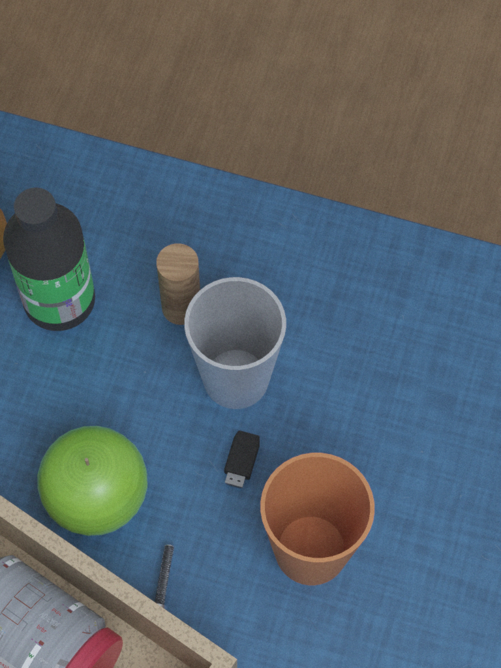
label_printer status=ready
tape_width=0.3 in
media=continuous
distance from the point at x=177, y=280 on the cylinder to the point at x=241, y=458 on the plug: 5.8 in.
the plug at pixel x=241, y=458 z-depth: 45.5 in.
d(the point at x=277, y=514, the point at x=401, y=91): 41.8 in.
